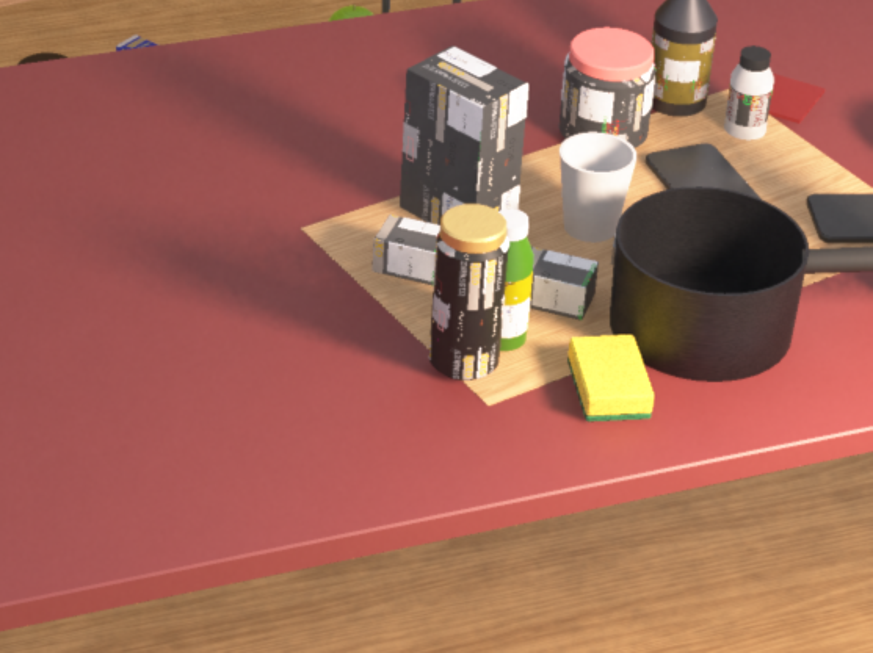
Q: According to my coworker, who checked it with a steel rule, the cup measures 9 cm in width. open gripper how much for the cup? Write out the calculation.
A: True span ≈ 9.0 cm (as stated)
There's nothing to calculate: the width is 9.0 cm.
